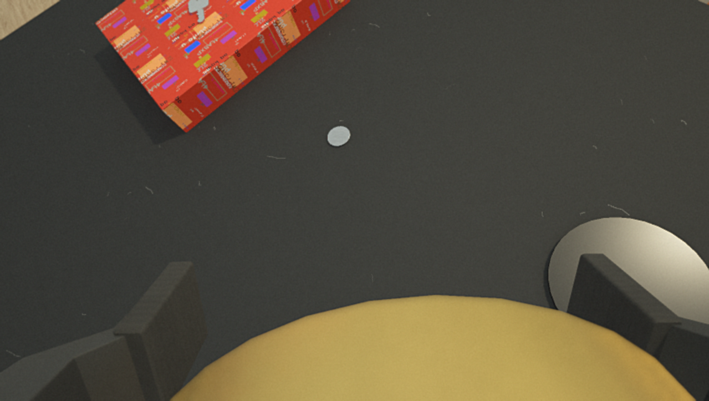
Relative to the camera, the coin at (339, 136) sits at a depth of 351 mm.
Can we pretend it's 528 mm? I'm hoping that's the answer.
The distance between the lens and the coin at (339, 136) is 351 mm.
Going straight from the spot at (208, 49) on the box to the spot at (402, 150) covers 231 mm.
